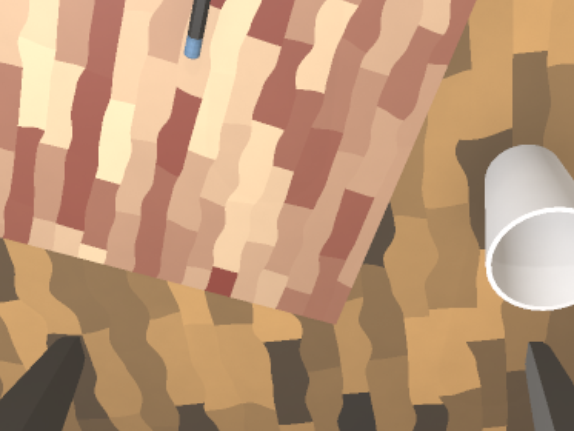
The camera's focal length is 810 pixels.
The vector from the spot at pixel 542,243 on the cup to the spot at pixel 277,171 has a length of 17 centimetres.
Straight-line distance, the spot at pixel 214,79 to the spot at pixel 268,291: 16 centimetres.
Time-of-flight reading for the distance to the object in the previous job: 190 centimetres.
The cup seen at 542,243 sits 49 centimetres from the camera.
